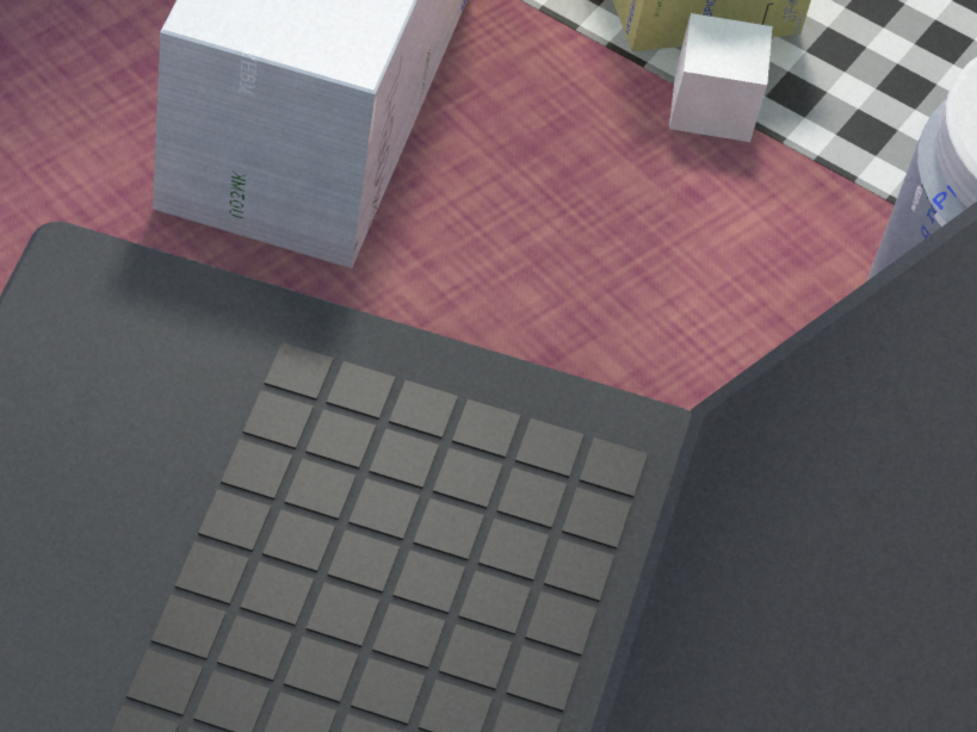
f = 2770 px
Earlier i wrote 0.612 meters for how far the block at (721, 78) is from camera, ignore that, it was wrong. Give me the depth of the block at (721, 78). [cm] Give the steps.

True size ≈ 2.9 cm
Edges: (675, 70), (766, 85)
Size in the image = √((766 - 675)² + (85 - 70)²) = 92 px
Distance = focal length × true size / size in the image = 2770 × 2.9 / 92 = 87.3 cm
